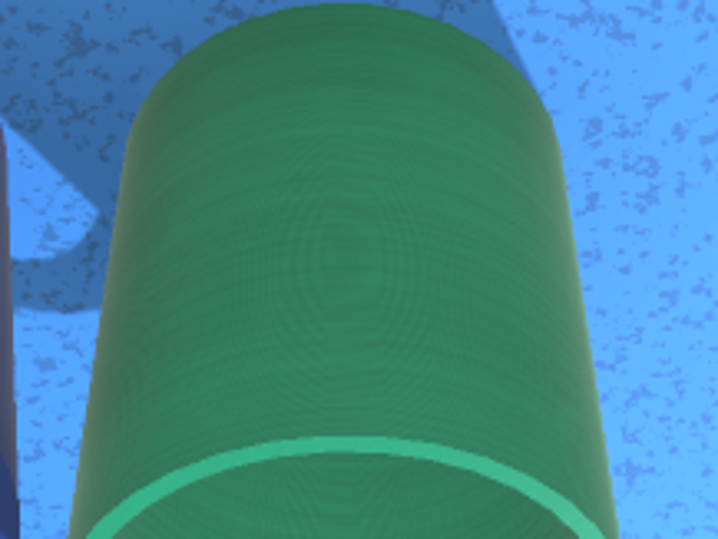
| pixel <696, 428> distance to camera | 15 in |
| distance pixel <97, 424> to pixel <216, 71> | 3 in |
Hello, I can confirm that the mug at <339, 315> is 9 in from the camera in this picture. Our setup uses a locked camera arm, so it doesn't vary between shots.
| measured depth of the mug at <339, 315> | 9 in |
